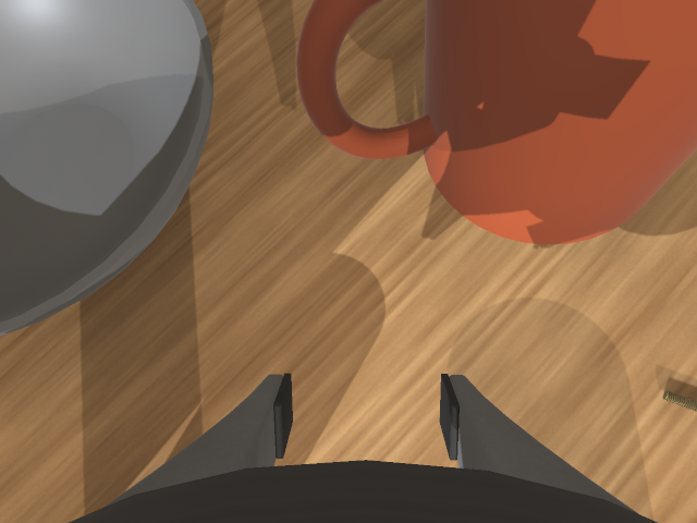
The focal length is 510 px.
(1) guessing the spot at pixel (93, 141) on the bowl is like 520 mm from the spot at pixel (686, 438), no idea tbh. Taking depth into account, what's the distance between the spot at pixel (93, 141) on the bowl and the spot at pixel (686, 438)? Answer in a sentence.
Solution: From the spot at pixel (93, 141) on the bowl to the spot at pixel (686, 438) it is 235 mm.
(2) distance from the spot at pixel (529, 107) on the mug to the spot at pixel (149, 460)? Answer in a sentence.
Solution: The direct distance between the spot at pixel (529, 107) on the mug and the spot at pixel (149, 460) works out to 154 mm.
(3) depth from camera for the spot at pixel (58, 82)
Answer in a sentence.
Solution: The spot at pixel (58, 82) has a depth from the camera of 221 mm.
